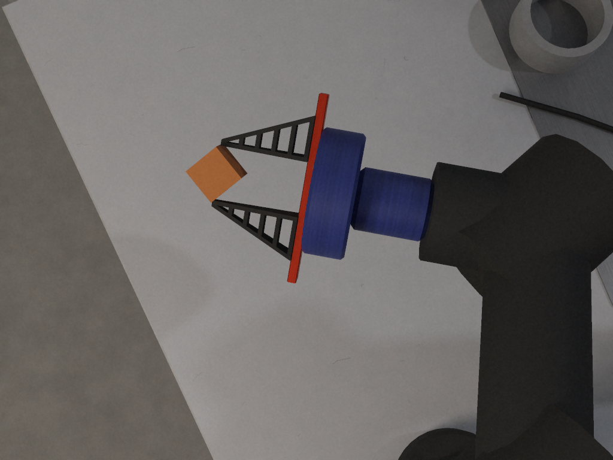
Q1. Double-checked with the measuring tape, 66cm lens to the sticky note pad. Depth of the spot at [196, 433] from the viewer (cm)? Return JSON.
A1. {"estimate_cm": 149.8}

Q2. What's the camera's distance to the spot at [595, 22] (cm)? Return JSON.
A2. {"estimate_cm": 88.1}

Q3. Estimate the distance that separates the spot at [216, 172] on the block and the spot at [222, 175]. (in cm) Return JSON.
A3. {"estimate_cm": 0.4}

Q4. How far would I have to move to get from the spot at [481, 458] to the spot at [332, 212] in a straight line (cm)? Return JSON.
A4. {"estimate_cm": 16.4}

